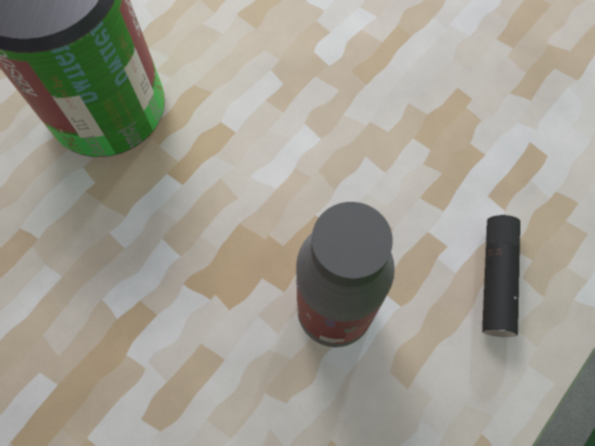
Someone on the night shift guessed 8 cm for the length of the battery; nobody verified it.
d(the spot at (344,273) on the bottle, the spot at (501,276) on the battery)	14 cm
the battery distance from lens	32 cm
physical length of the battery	7 cm
